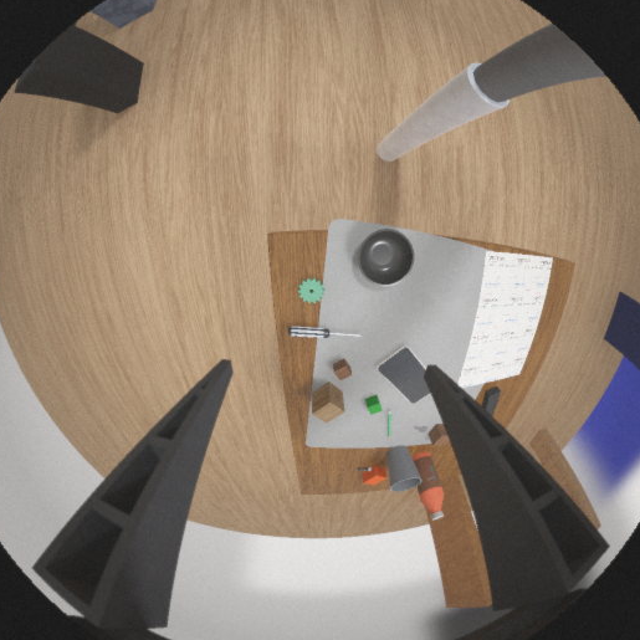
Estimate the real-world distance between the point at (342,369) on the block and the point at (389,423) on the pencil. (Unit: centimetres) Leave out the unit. 20.8
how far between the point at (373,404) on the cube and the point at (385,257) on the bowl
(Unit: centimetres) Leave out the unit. 27.1
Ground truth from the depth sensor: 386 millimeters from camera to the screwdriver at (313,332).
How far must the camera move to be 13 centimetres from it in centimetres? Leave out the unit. 25.6
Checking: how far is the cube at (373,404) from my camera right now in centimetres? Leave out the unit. 45.2
